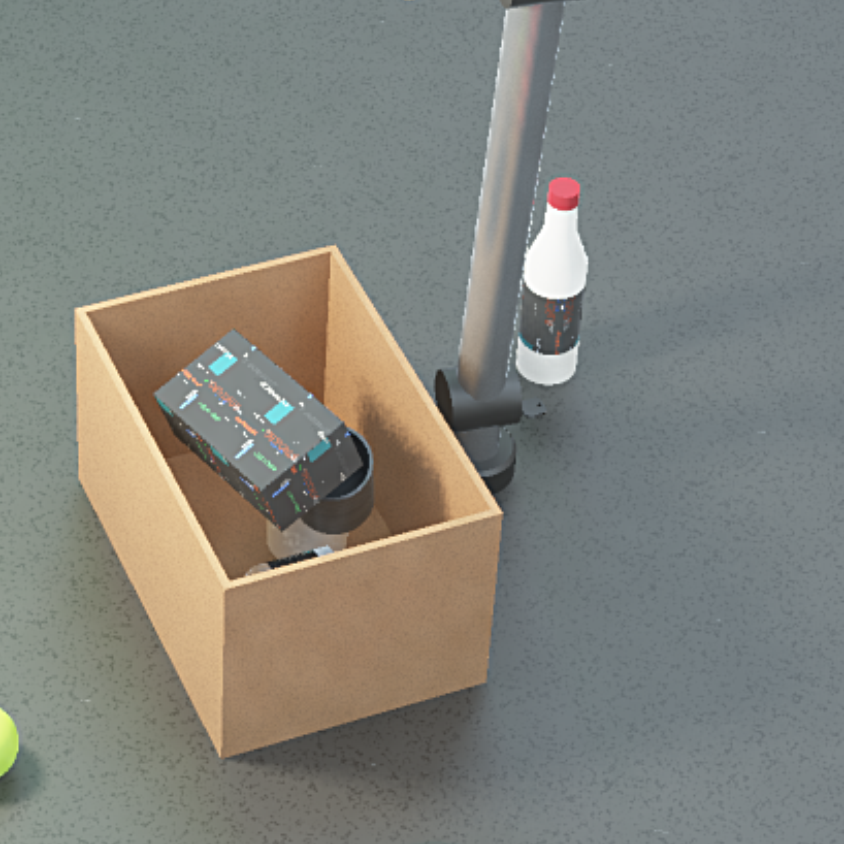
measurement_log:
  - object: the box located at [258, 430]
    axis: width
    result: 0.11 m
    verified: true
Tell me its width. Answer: 0.11 m wide.
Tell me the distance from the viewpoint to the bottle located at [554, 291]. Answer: 3.45 m from the camera.
